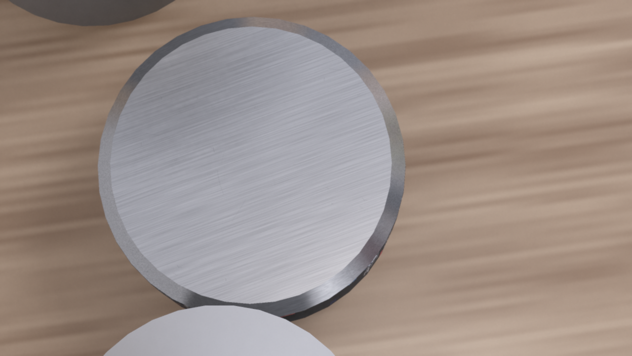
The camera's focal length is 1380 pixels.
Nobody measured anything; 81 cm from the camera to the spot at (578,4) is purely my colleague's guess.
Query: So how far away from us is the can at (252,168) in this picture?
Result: 37.7 cm
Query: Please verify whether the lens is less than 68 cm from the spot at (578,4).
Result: Yep
